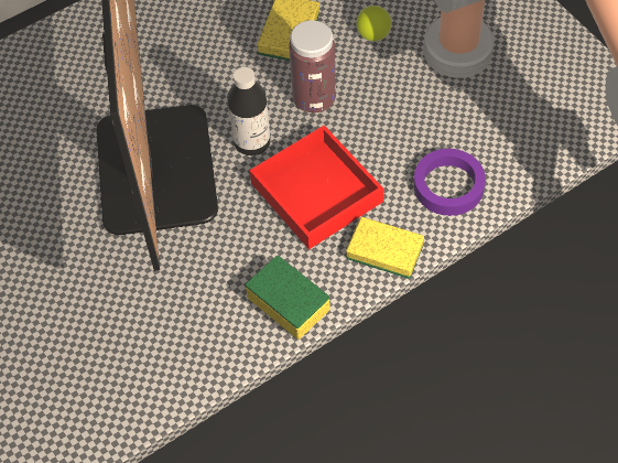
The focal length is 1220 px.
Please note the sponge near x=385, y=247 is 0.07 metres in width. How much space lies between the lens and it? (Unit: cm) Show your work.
Physical size ≈ 7.0 cm (as stated)
Edge pixels: (378, 268), (391, 227)
Size in the image = sqrt((391 - 378)^2 + (268 - 227)^2) = 43 px
Distance = focal length * physical size / size in the image = 1220 * 7.0 / 43 = 198.6 cm
